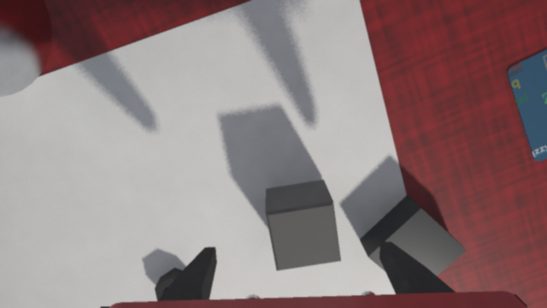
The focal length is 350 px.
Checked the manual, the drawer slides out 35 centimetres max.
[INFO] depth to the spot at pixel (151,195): 19 centimetres
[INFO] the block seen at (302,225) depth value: 16 centimetres
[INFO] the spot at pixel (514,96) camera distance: 17 centimetres
